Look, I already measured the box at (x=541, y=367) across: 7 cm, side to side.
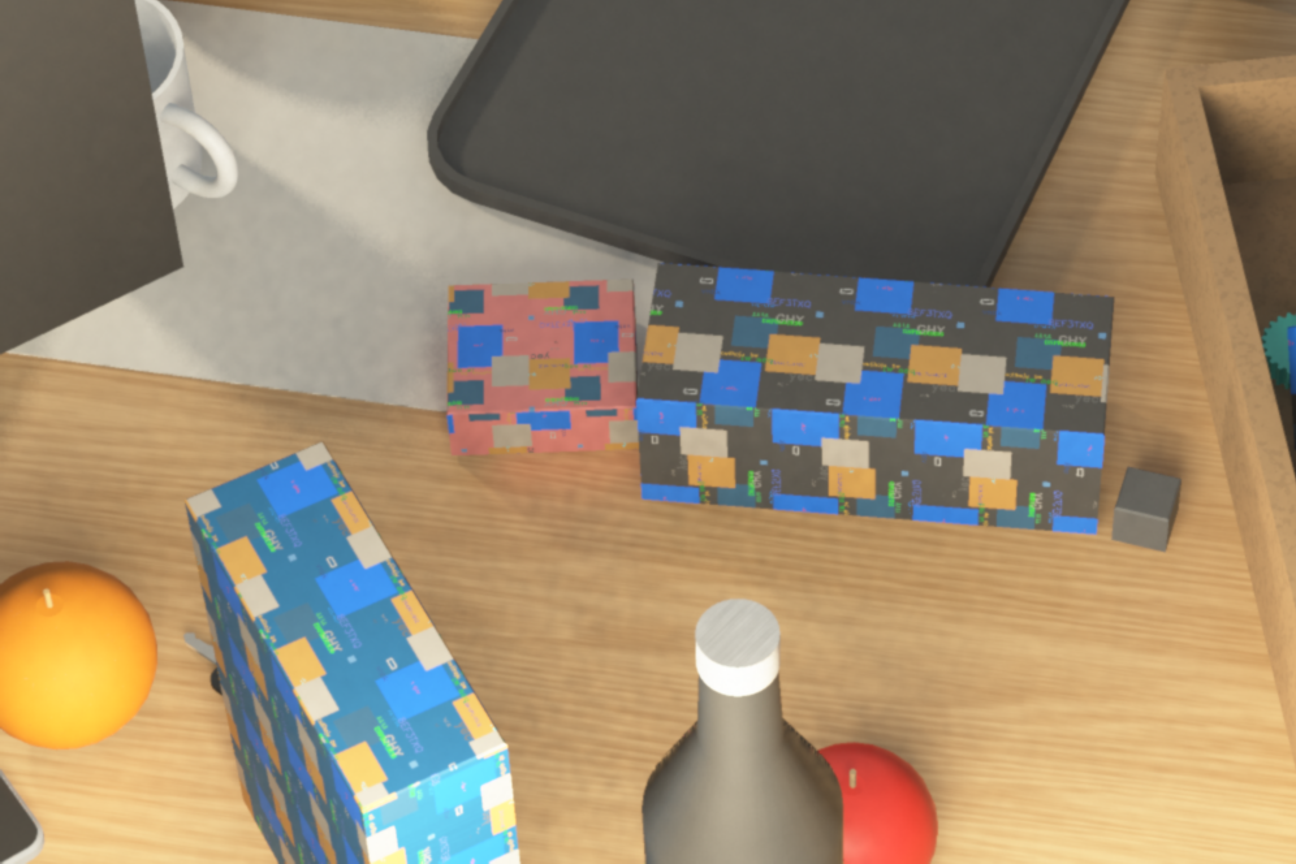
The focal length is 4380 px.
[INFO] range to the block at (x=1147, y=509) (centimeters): 159
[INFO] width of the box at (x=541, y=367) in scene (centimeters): 7
